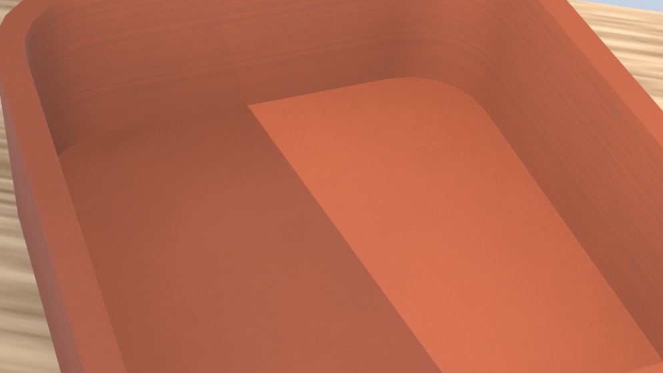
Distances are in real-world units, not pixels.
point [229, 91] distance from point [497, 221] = 2.9 inches.
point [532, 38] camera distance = 10.8 inches.
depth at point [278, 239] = 10.5 inches.
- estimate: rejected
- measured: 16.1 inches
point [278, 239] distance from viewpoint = 16.1 inches.
